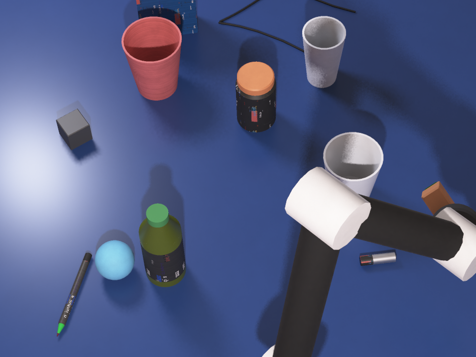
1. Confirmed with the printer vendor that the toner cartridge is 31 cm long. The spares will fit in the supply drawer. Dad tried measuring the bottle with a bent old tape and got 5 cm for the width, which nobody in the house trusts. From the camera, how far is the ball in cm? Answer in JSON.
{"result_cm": 167}
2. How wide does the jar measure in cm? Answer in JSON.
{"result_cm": 6}
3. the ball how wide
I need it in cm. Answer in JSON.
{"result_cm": 6}
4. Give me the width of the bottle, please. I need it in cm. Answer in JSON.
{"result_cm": 6}
